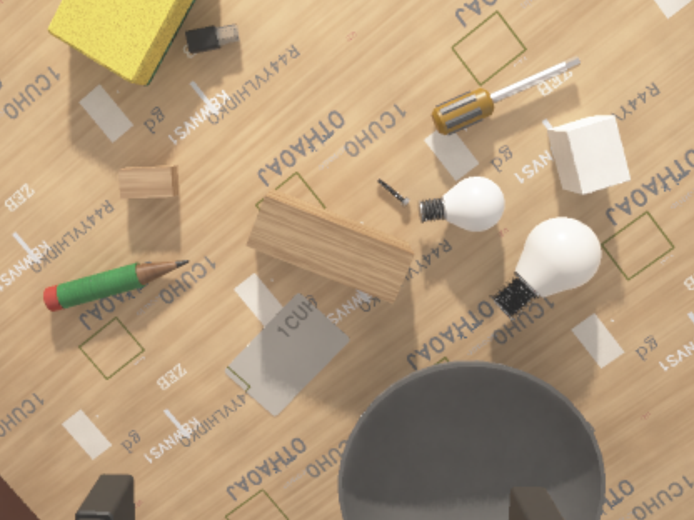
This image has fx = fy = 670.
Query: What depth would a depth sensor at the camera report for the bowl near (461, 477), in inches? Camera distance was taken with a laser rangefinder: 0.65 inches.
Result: It looks closer to 20.9 inches, so I'd double-check that 0.65 inches.
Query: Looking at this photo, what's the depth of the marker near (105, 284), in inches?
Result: 19 inches
